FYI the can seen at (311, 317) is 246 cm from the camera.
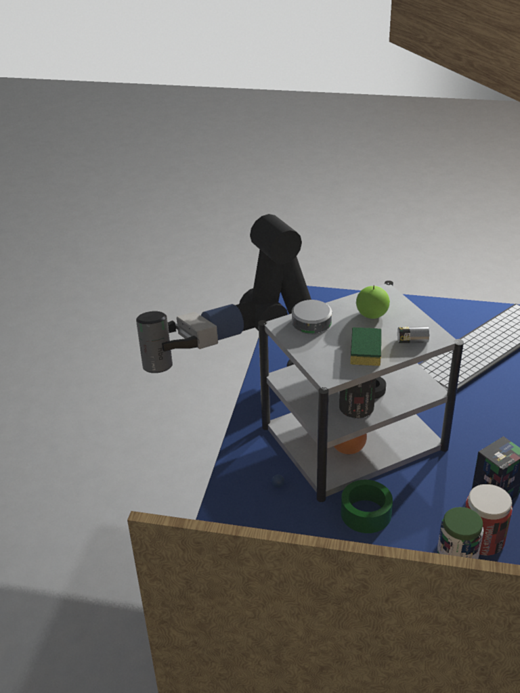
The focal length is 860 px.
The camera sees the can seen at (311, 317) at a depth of 246 cm.
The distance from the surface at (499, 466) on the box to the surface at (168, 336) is 102 cm.
